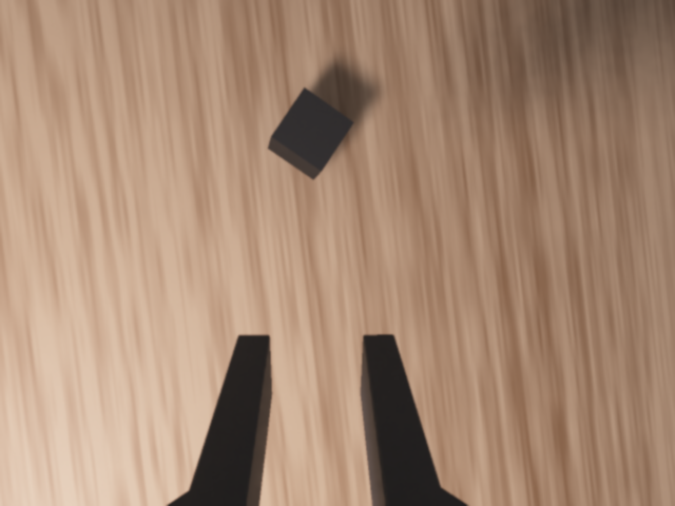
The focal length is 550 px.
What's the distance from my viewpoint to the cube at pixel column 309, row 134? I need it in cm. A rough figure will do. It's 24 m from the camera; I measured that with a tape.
24 m can't be right. It looks like about 24 centimeters.

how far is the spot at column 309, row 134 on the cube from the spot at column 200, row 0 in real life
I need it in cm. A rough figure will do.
About 9 centimeters

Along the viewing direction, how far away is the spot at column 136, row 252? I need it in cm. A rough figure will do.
About 25 centimeters

